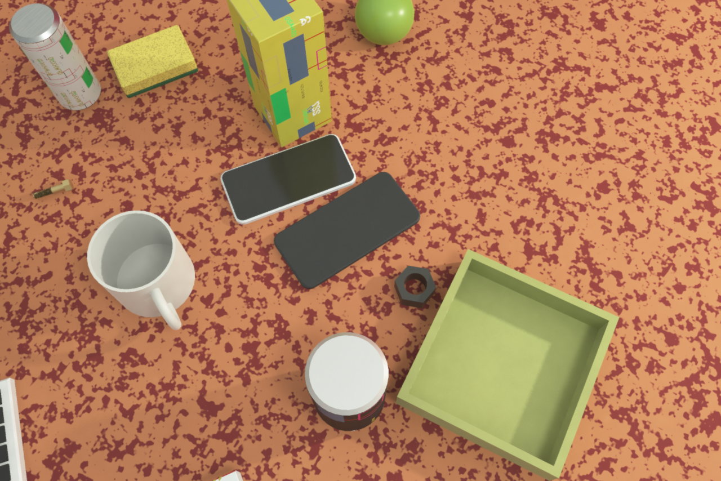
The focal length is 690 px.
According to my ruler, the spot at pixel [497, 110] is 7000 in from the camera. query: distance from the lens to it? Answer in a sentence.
7000 in can't be right. It looks like about 33.2 in.

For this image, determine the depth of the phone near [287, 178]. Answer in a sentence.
That's 31.5 in.

